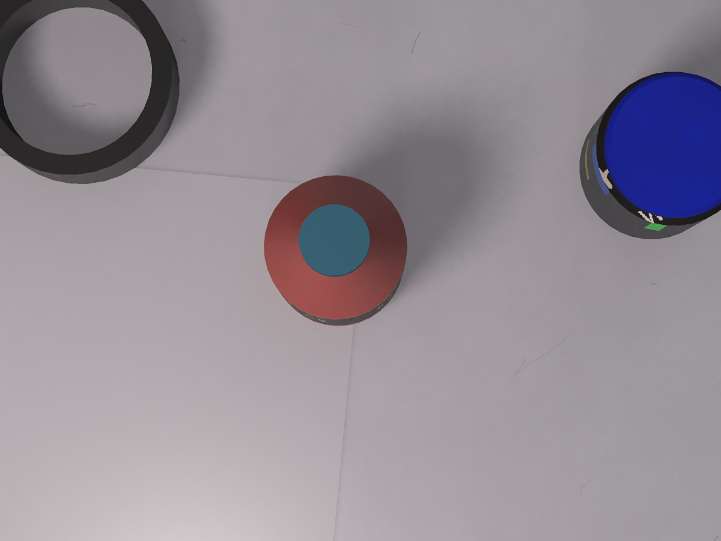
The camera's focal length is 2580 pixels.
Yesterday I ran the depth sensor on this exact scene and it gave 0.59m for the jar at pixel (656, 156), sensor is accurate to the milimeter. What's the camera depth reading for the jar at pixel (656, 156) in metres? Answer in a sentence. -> That's 0.59m.
